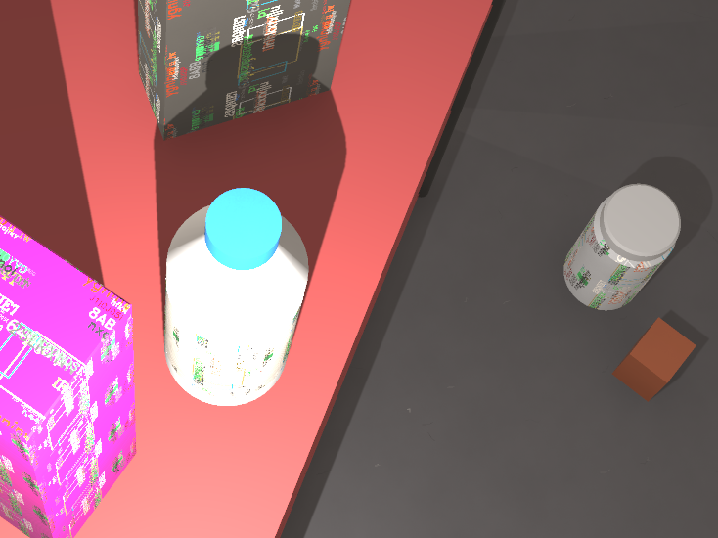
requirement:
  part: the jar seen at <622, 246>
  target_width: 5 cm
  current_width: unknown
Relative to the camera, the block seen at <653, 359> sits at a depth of 127 cm.
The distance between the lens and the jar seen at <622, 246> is 123 cm.
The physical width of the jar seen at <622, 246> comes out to 6 cm.
